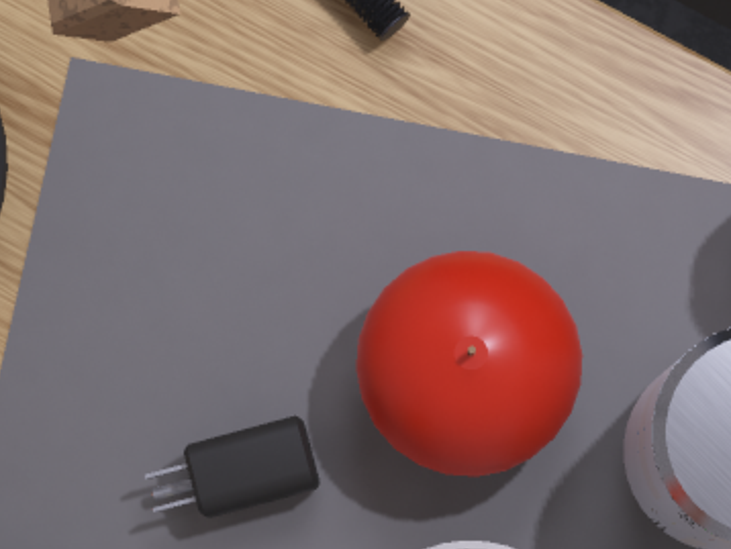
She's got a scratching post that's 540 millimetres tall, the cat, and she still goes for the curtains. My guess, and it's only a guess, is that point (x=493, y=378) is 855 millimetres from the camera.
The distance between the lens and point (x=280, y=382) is 835 millimetres.
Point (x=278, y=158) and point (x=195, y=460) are 125 millimetres apart.
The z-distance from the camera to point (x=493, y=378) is 759 millimetres.
